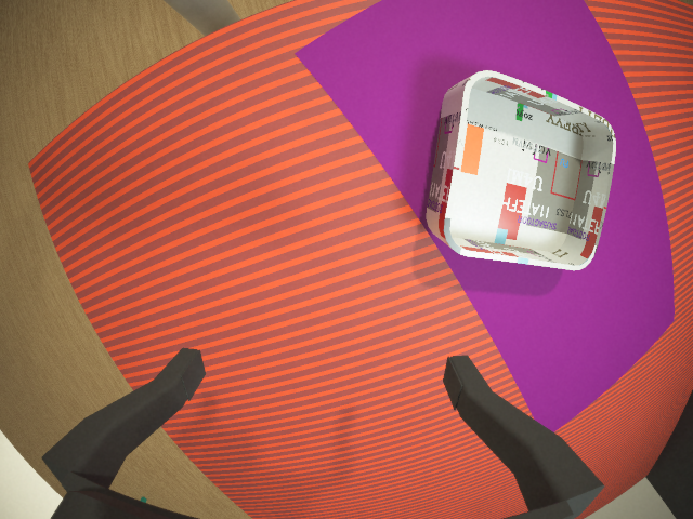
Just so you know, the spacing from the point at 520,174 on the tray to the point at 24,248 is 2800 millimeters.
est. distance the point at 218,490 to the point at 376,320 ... 3050 millimeters.
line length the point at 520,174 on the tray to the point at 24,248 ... 2800 millimeters.
